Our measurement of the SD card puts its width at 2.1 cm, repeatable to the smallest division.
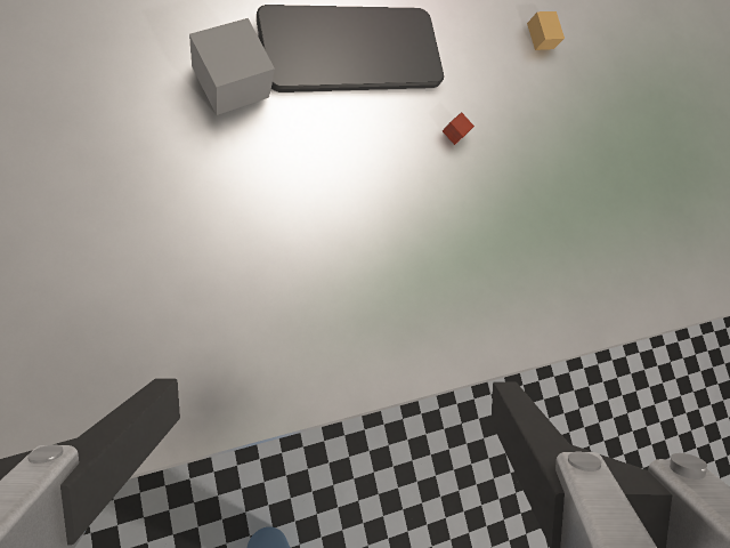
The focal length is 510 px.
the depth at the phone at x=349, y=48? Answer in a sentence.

The camera is 42.7 cm from the phone at x=349, y=48.

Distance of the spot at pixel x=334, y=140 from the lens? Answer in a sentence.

I'd say 41.6 cm.

